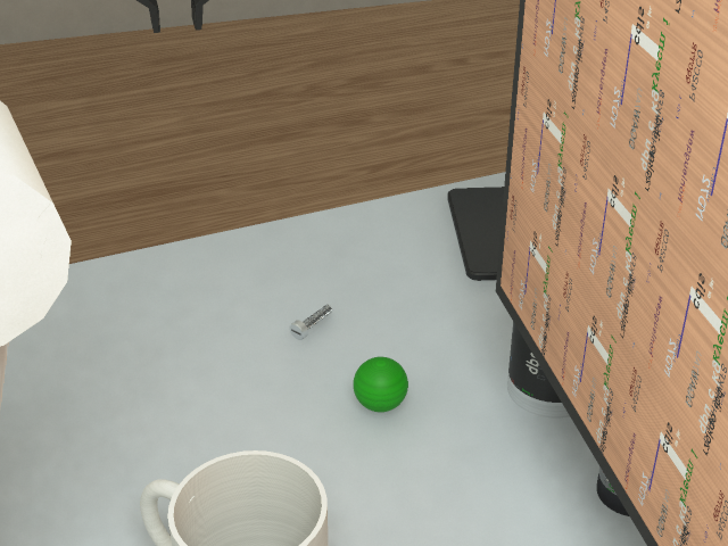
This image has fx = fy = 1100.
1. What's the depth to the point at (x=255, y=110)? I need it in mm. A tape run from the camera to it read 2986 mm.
2986
